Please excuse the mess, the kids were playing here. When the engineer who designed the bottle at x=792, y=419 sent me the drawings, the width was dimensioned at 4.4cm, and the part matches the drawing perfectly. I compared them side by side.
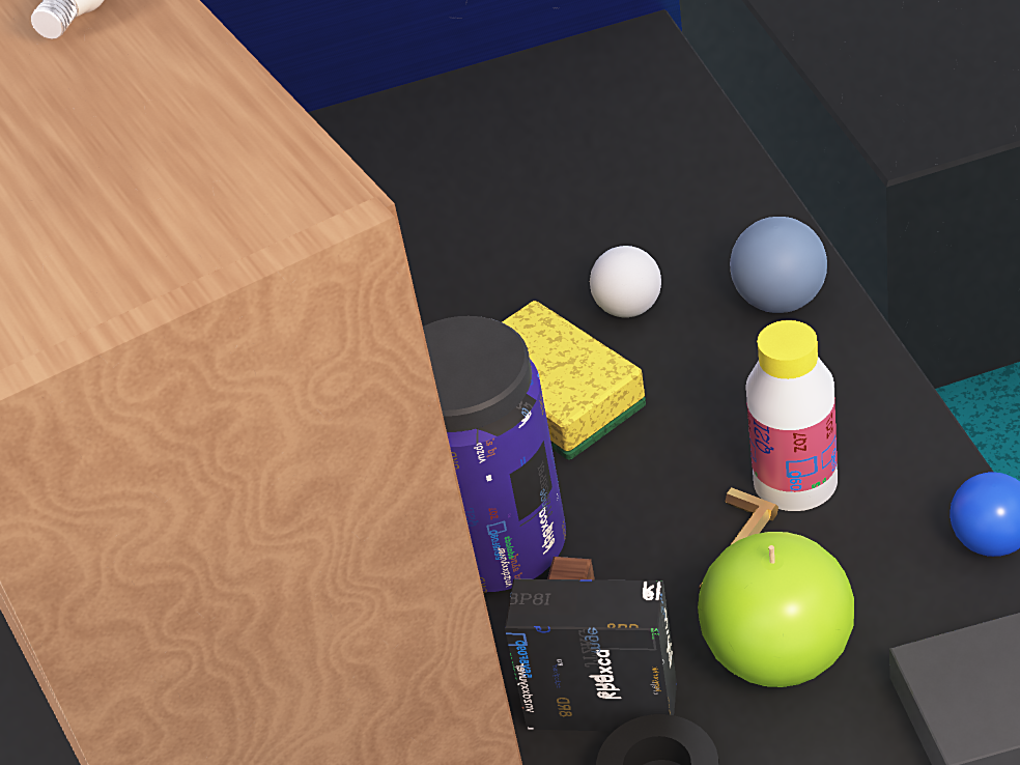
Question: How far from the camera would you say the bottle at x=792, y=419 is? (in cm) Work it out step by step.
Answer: Real span = 4.4 cm (given)
Opposite edges: (748, 417), (834, 413)
Span in pixels = sqrt((834 - 748)^2 + (417 - 413)^2) = 86 px
Focal length: about 1950 px
Depth = focal length * real span / span in pixels = 1950 * 4.4 / 86 = 99.8 cm
